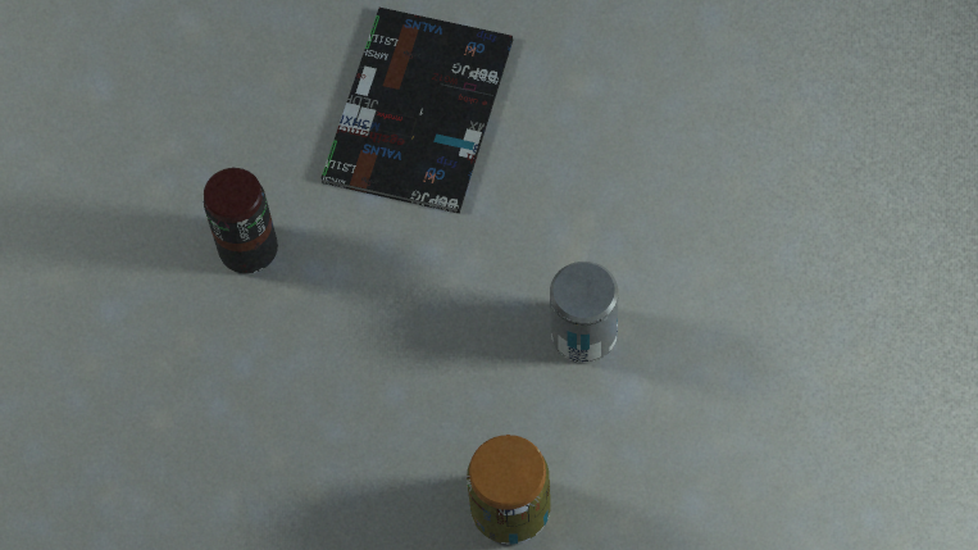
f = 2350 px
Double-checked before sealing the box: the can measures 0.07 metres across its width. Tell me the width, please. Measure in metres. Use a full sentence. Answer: The can has a width of 0.07 metres.
